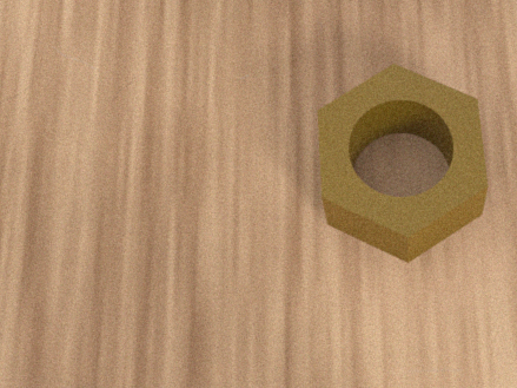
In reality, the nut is 0.038 meters wide.
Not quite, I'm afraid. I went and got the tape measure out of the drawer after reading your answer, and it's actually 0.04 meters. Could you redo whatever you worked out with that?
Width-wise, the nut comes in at 0.04 meters.
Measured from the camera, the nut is 0.282 meters away.
